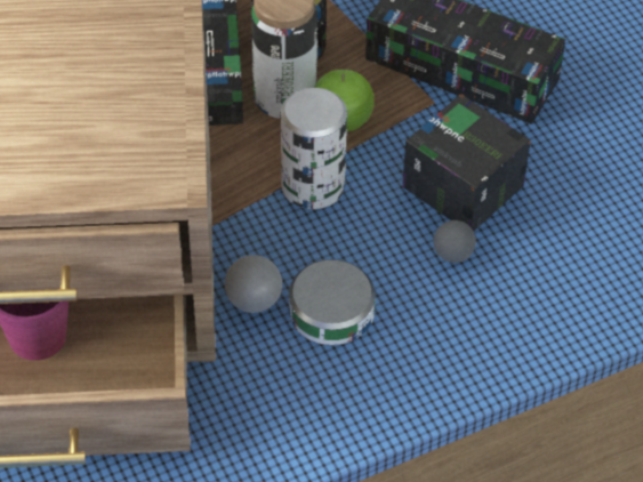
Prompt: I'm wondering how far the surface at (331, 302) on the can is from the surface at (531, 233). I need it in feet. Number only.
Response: 0.8

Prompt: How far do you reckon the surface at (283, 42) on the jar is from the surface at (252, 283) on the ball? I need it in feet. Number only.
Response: 0.9

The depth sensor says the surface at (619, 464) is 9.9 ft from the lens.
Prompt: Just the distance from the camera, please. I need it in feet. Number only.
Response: 9.9

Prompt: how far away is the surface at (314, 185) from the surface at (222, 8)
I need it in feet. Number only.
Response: 1

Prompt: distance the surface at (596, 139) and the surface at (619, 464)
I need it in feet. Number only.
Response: 3.3

